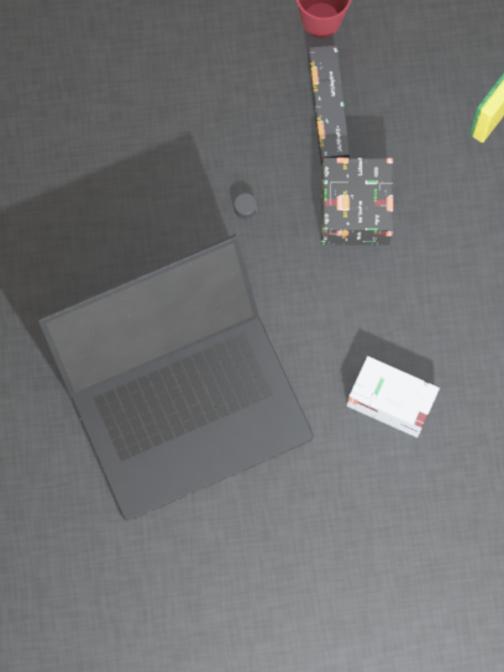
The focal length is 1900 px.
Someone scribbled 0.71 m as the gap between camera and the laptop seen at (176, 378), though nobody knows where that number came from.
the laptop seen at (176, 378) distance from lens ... 3.02 m
